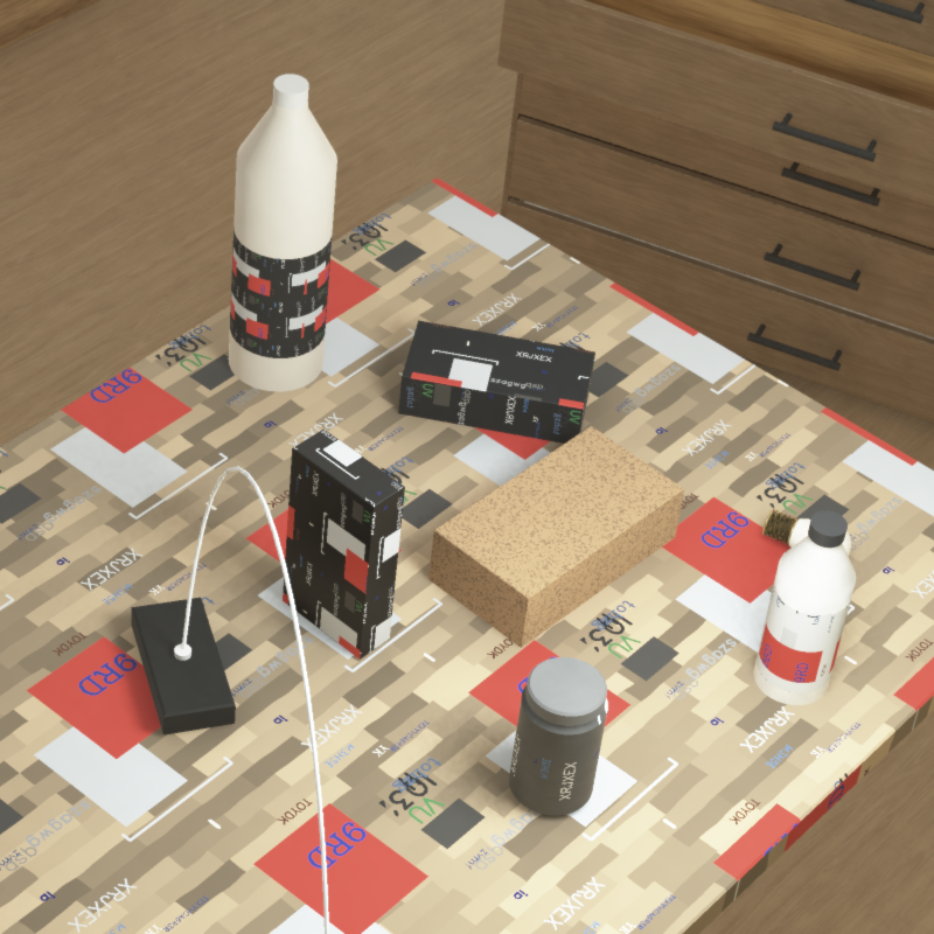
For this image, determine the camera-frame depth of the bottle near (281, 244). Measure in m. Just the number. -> 2.41
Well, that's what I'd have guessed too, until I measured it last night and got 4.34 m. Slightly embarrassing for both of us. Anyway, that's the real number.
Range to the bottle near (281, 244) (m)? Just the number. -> 4.34
